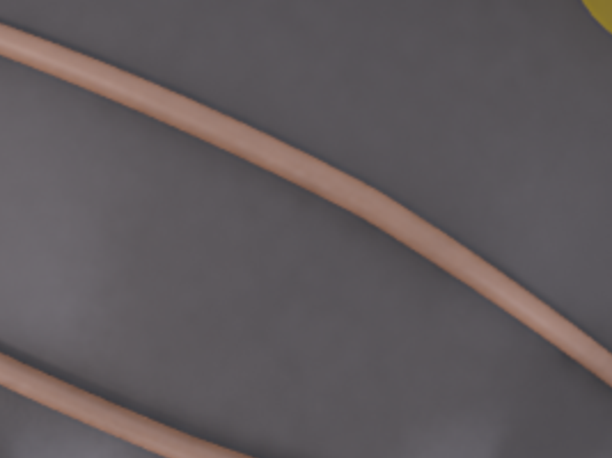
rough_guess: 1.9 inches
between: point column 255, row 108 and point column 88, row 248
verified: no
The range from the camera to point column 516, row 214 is 4.7 inches.
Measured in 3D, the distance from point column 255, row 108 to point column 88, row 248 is 1.7 inches.
